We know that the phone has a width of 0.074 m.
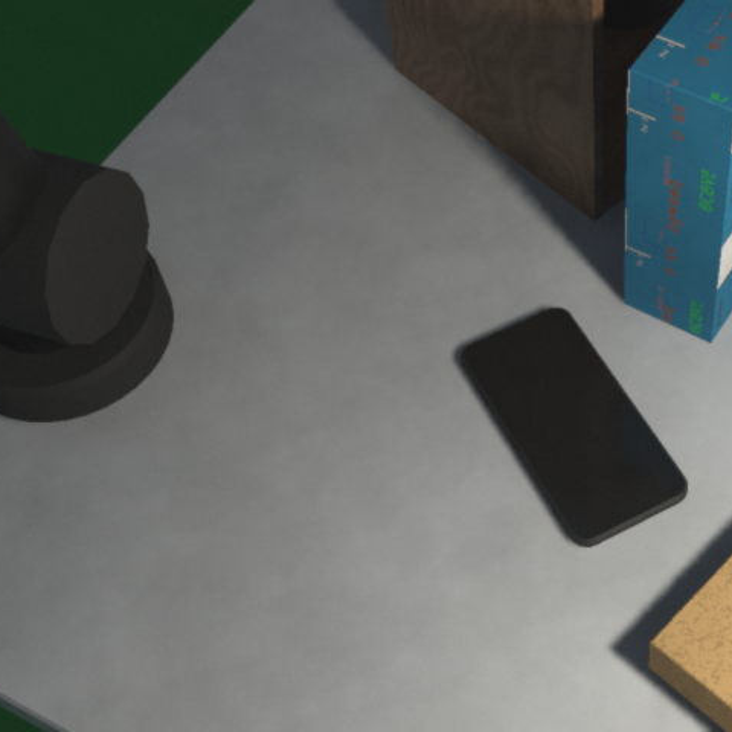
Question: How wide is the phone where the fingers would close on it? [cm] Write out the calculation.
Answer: Actual size = 7.4 cm (as stated)
No estimate is needed, so the answer is 7.4 cm.
